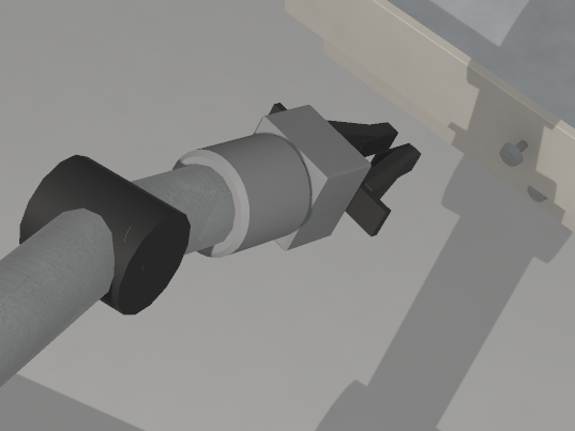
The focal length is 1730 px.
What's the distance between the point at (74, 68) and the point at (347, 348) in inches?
About 23.2 inches apart.

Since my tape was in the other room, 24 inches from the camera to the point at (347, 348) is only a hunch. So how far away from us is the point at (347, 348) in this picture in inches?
Estimated at 84.1 inches.

